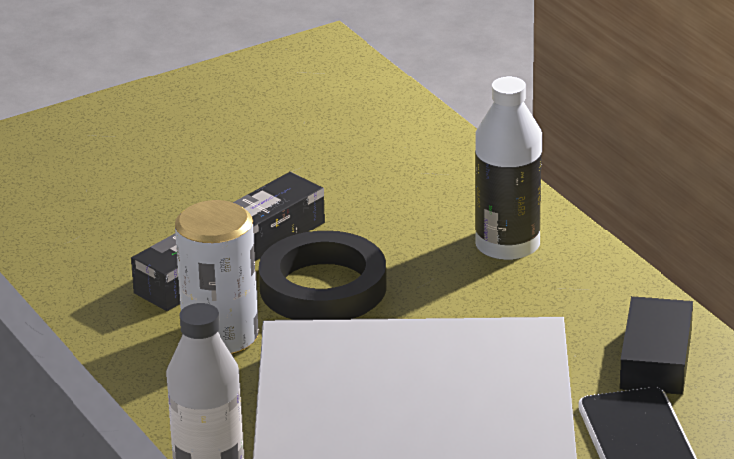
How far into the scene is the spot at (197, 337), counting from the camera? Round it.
211 cm
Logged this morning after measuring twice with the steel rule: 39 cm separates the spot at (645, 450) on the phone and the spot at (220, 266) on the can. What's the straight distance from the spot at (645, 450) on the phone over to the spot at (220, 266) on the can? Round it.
39 cm
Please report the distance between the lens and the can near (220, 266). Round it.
233 cm
